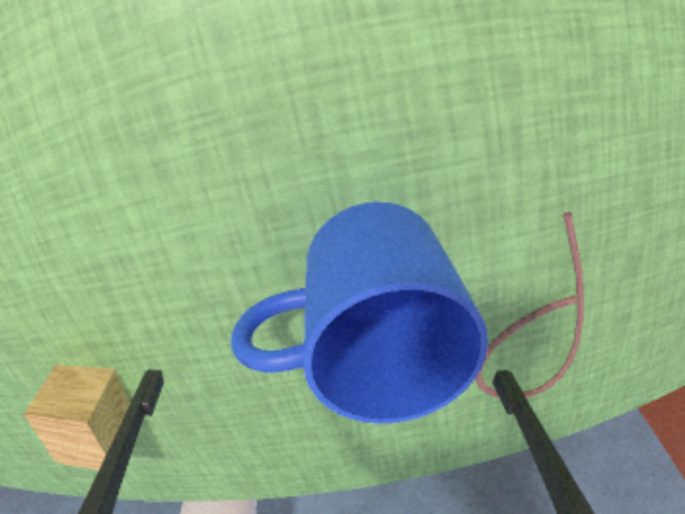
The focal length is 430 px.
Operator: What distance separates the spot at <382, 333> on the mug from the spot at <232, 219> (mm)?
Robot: 103
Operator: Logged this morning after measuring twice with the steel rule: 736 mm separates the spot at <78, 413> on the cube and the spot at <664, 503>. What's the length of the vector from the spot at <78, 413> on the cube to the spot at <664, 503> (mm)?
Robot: 736
